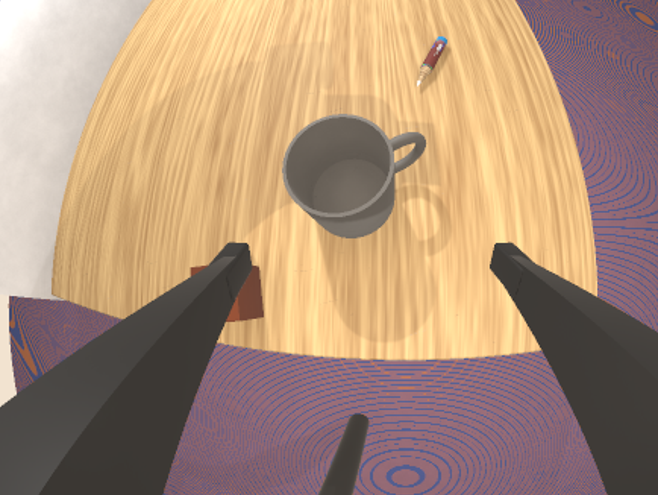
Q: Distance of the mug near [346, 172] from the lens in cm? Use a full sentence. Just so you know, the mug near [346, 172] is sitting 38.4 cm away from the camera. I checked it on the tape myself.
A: In camera coordinates, the mug near [346, 172] has a depth of 38.4 cm.
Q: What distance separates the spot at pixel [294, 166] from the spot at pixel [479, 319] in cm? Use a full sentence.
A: Measured in 3D, the distance from the spot at pixel [294, 166] to the spot at pixel [479, 319] is 29.1 cm.
